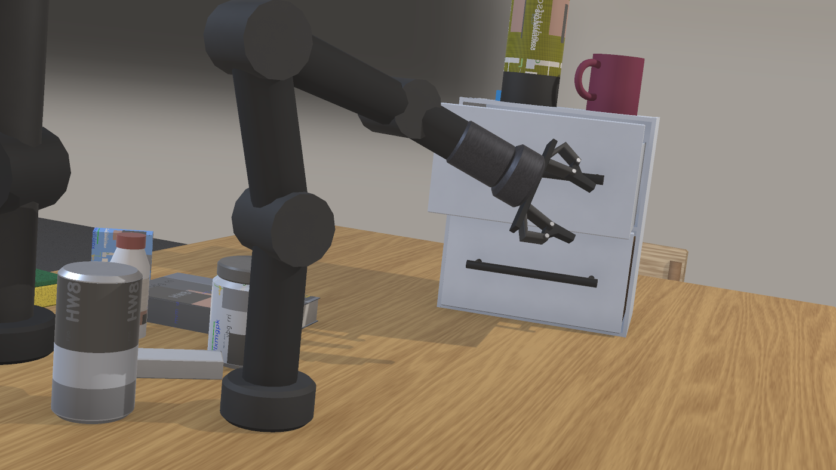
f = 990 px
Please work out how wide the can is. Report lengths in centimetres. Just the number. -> 6.4
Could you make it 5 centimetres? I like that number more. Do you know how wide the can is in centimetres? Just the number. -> 6.4
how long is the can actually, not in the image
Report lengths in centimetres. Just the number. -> 13.1
